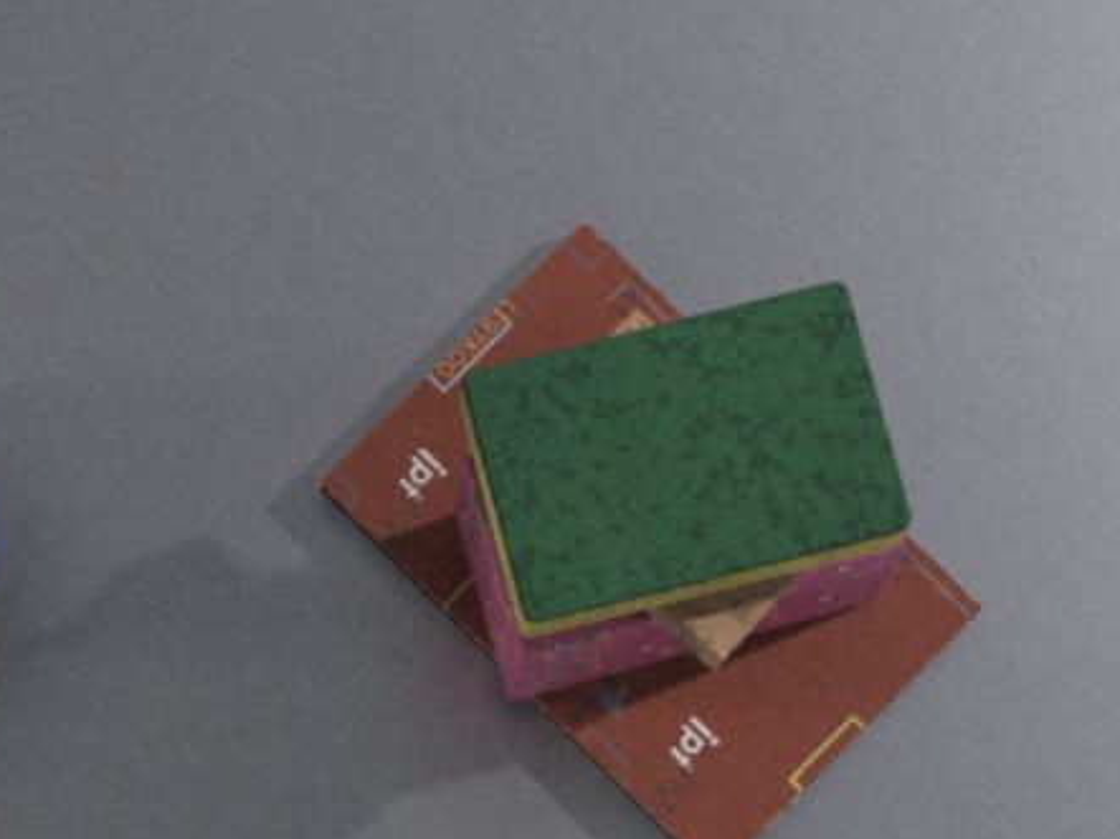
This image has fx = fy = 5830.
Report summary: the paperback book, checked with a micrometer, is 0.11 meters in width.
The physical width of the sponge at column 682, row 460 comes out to 0.08 meters.
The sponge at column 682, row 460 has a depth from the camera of 1.64 meters.
